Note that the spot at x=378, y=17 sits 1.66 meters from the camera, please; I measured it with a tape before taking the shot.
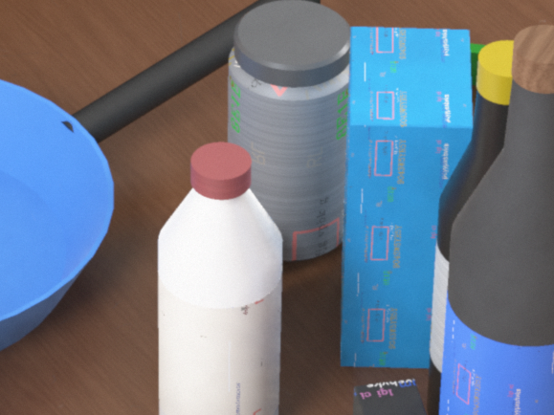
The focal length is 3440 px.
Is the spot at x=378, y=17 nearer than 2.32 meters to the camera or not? Yes.
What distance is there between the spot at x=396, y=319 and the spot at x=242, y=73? Approx. 0.12 meters.
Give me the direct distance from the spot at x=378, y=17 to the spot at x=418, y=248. Approx. 0.26 meters.
